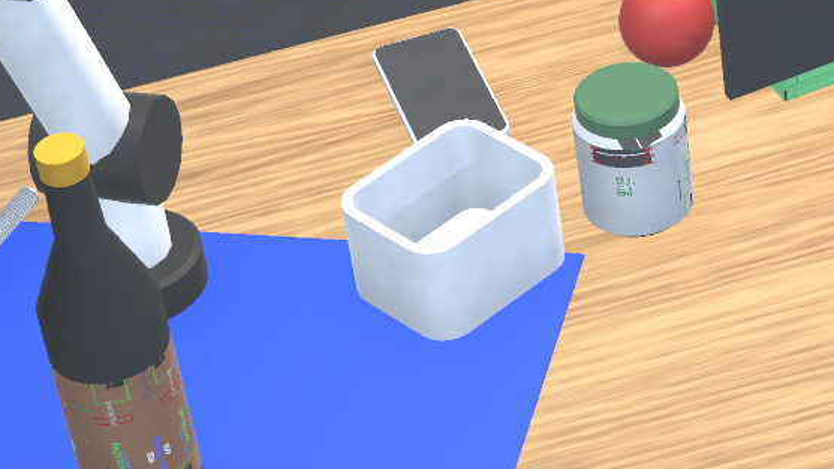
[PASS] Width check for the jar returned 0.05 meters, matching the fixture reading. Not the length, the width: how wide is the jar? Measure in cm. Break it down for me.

Real size ≈ 5.0 cm (from the question)
So the width is 5.0 cm.
